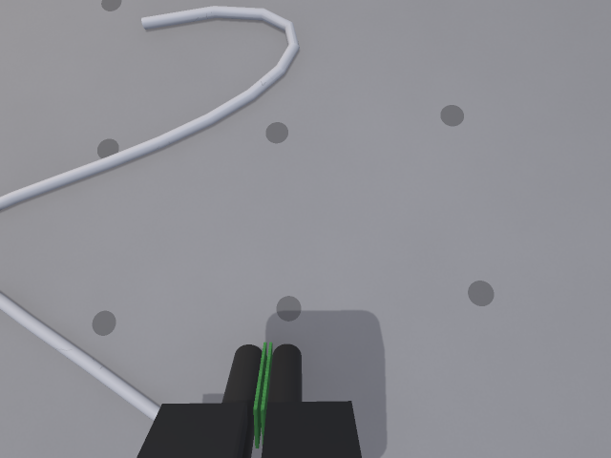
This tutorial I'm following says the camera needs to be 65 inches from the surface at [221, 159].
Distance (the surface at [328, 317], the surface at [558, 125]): 4 inches
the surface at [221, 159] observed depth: 6 inches
